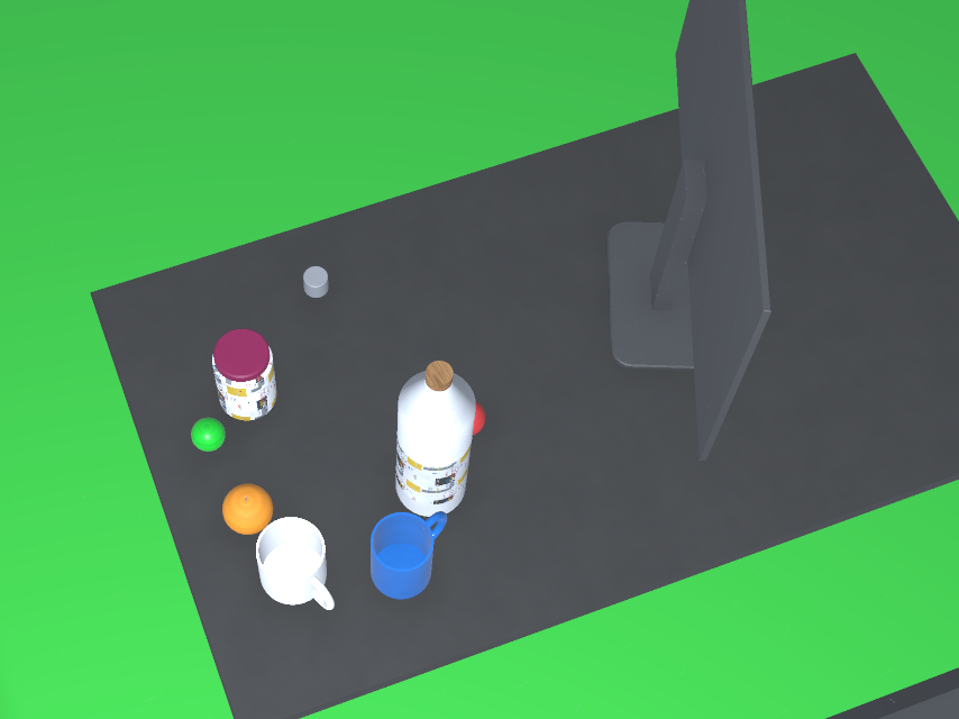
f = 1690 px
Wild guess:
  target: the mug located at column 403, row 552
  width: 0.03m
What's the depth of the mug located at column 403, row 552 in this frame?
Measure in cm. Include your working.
Real span ≈ 7.6 cm
Edge pixels: (371, 554), (432, 554)
Span in pixels = 432 − 371 = 61 px
Depth = focal length × real span ÷ span in pixels = 1690 × 7.6 ÷ 61 = 210.6 cm
